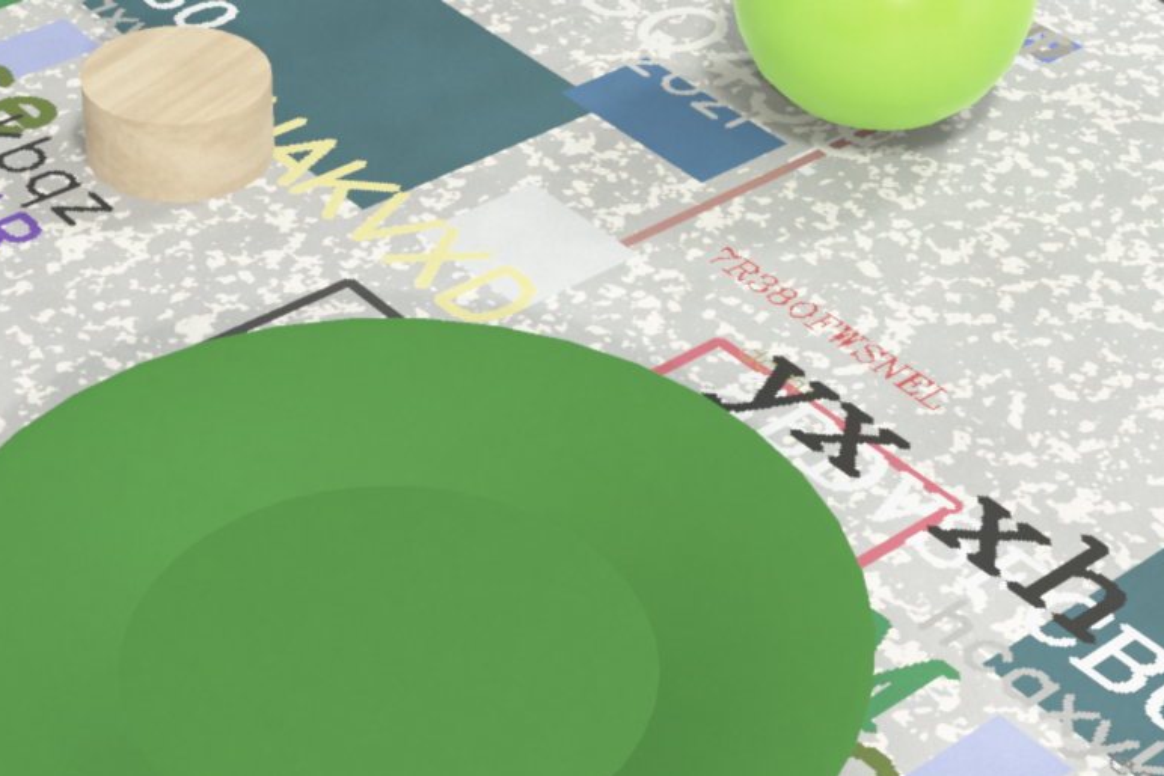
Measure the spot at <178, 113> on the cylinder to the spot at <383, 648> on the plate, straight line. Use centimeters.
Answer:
16.1 centimeters
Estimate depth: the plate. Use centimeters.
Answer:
46.7 centimeters
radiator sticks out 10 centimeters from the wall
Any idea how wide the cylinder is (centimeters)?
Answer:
4.1 centimeters
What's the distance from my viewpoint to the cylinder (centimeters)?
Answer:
57.1 centimeters
